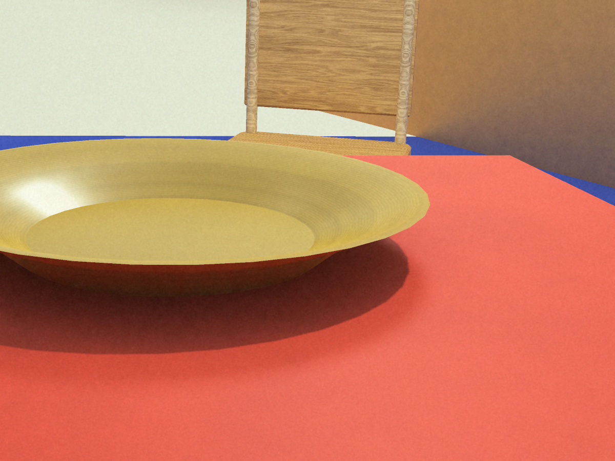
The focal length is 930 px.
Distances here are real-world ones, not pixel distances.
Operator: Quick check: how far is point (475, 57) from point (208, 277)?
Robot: 4.559 m
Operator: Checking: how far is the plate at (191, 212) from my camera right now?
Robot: 0.318 m
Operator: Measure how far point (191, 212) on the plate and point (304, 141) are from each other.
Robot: 1.974 m
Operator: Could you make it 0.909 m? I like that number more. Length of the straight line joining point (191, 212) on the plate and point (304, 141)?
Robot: 1.974 m
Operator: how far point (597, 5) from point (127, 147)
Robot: 3.973 m
